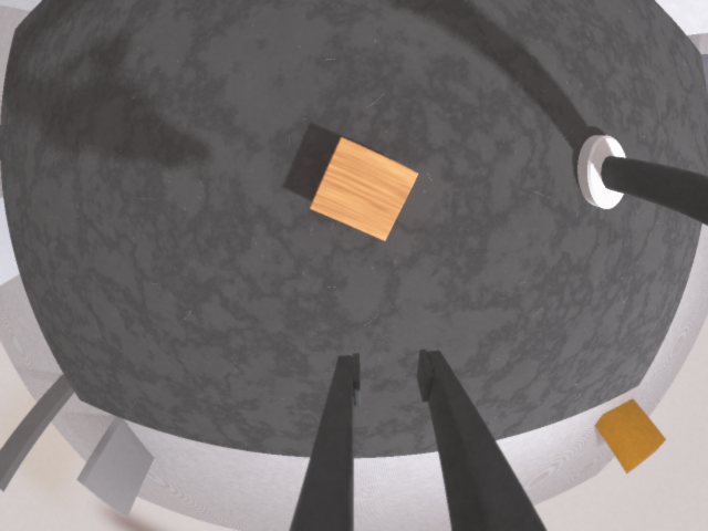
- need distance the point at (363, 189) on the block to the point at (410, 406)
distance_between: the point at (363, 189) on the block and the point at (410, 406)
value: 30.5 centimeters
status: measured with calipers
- It comes to 30.5 centimeters.
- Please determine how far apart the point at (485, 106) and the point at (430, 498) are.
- 282.2 centimeters
